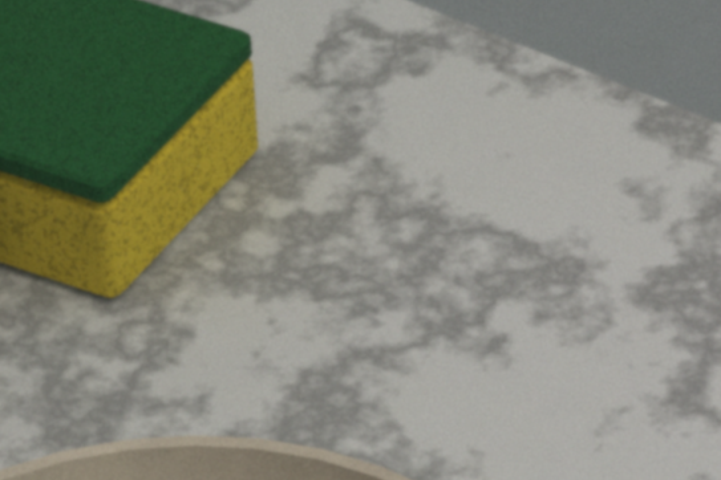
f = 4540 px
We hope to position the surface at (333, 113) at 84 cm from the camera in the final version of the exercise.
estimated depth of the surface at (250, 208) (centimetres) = 99.1
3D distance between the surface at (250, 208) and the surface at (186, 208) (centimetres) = 1.6
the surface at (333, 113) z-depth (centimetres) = 101.8
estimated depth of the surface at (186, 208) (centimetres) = 98.2
